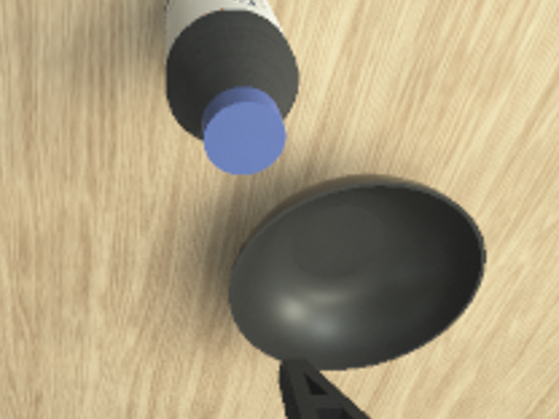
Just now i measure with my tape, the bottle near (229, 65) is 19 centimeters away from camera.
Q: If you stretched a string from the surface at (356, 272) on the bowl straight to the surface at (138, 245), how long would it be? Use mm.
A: about 150 mm
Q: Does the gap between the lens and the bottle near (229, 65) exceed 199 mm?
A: no
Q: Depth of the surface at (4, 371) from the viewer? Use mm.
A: about 416 mm
